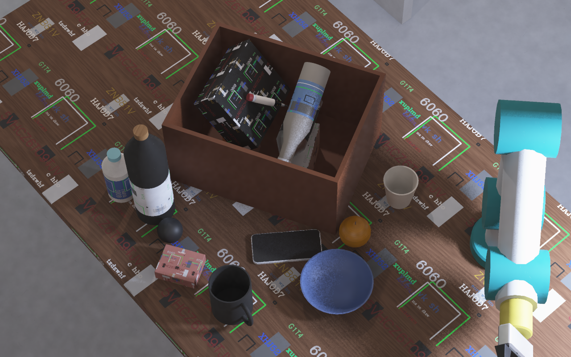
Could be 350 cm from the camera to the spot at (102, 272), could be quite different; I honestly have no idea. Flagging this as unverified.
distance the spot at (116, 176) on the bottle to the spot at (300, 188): 41 cm
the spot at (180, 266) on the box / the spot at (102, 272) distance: 104 cm
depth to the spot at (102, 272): 376 cm
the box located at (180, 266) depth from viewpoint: 277 cm
